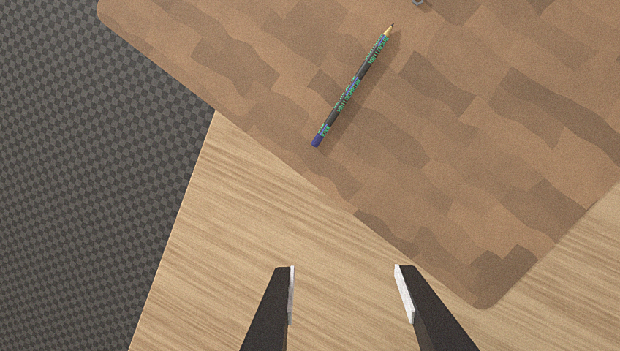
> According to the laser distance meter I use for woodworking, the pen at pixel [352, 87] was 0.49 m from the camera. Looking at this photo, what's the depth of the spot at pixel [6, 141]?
1.686 m.
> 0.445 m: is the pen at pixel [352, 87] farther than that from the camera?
yes
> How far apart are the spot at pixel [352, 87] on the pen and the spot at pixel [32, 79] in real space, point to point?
I get 1.612 m.
